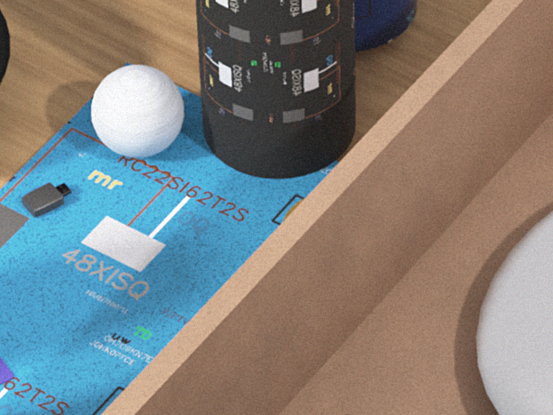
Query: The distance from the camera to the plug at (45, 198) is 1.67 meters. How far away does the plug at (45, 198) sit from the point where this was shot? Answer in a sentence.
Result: Along the camera's viewing axis, the plug at (45, 198) is 1.67 meters out.
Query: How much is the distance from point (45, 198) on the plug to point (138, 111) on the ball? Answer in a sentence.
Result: The direct distance between point (45, 198) on the plug and point (138, 111) on the ball works out to 0.05 meters.
